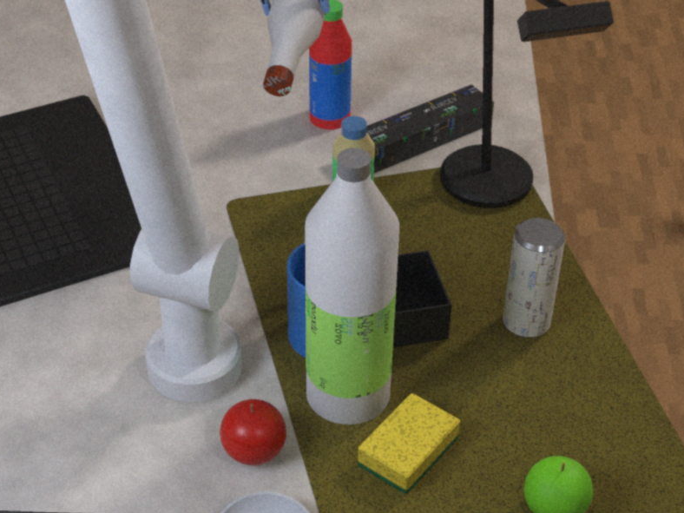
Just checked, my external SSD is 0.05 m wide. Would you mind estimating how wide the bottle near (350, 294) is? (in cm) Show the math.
Depth ≈ 124.9 cm
Edges: (305, 286), (395, 286)
Size in pixels = 395 − 305 = 90 px
Focal length ≈ 1310 px
Real size = depth × size in pixels / focal length = 124.9 × 90 / 1310 = 8.6 cm
